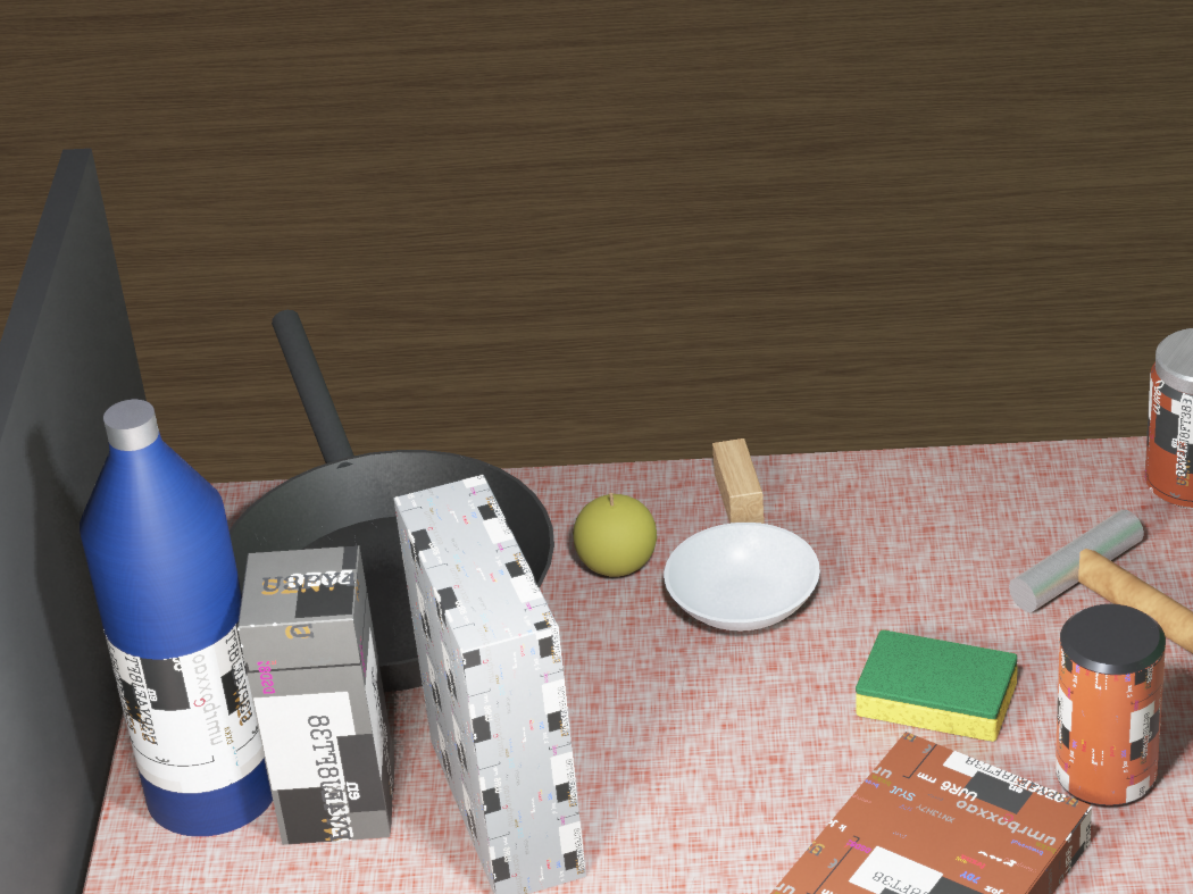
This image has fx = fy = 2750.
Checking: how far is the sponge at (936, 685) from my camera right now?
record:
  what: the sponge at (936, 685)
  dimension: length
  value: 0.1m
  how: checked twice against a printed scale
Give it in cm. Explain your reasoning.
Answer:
True size ≈ 10.0 cm (given)
Opposite edges: (862, 670), (1011, 698)
Size in pixels = sqrt((1011 - 862)^2 + (698 - 670)^2) = 152 px
Distance = focal length * true size / size in pixels = 2750 * 10.0 / 152 = 180.9 cm
